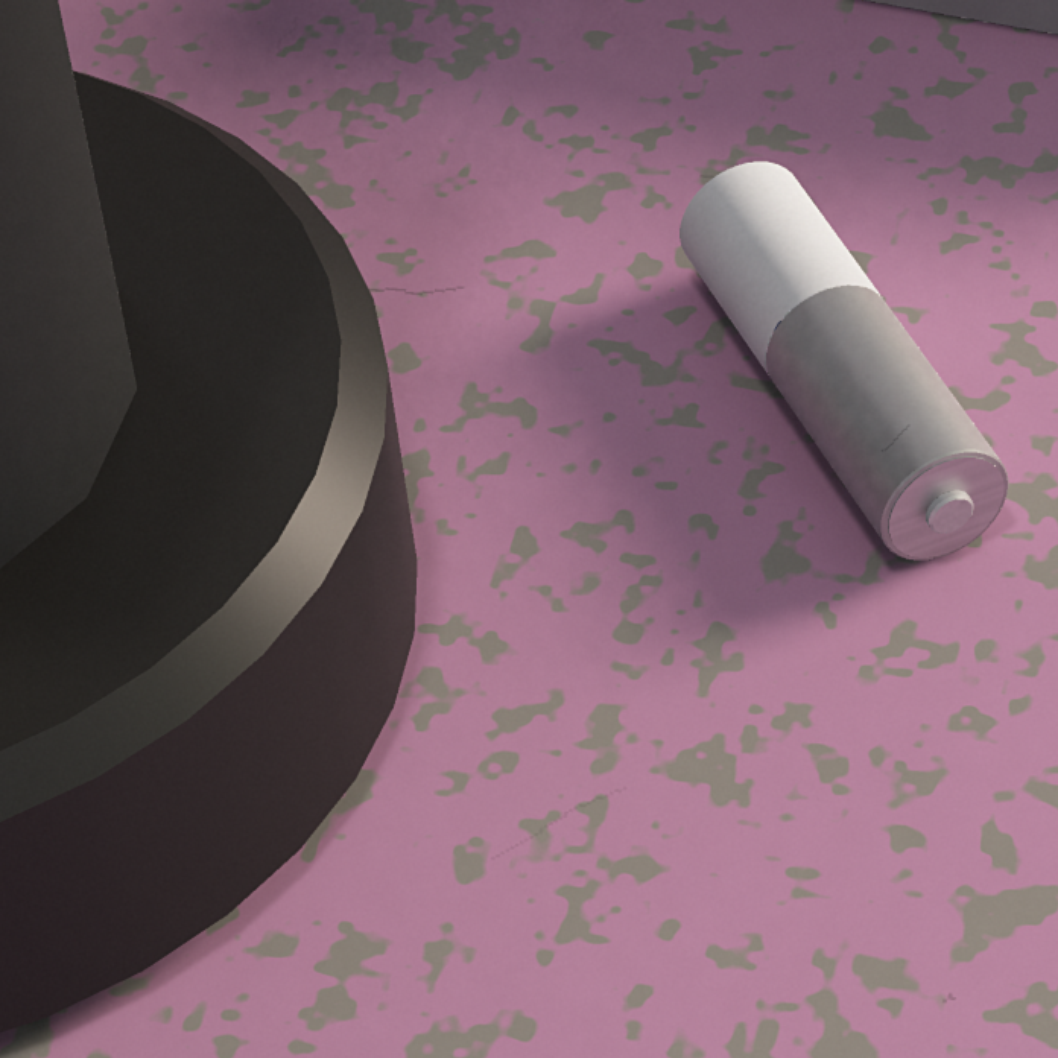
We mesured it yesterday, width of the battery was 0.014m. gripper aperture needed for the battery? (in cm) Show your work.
Actual size ≈ 1.4 cm (as stated)
There's nothing to calculate: the width is 1.4 cm.
